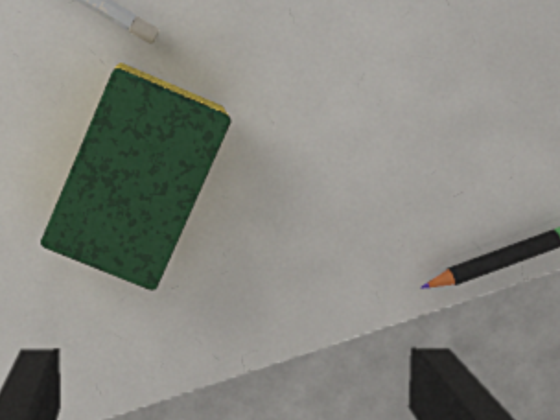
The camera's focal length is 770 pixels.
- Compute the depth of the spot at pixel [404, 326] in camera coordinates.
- 51.9 inches.
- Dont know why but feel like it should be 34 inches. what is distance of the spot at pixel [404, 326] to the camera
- 51.9 inches.
